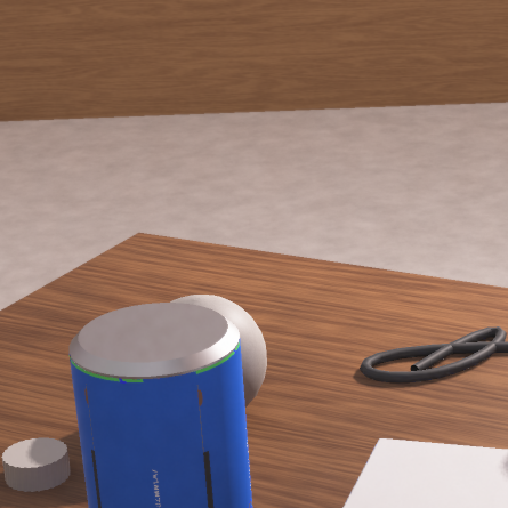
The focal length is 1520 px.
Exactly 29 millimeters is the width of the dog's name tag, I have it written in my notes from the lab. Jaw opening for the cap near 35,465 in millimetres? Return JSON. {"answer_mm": 31}
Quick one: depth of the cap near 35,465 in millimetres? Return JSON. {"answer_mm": 722}
